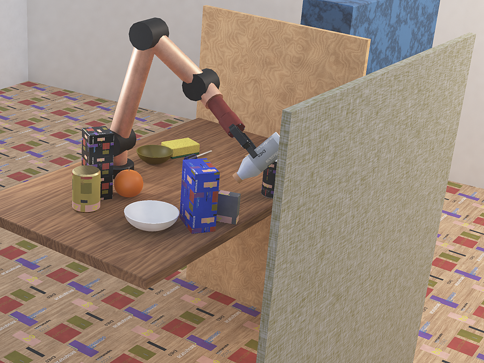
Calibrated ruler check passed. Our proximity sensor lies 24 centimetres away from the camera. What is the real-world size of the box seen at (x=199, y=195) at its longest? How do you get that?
Distance ≈ 211.3 cm
Opposite edges: (197, 232), (201, 158)
Apparent size = sqrt((201 - 197)^2 + (232 - 158)^2) = 74 px
Focal length ≈ 820 px
Real size = distance * apparent size / focal length = 211.3 * 74 / 820 = 19.1 cm
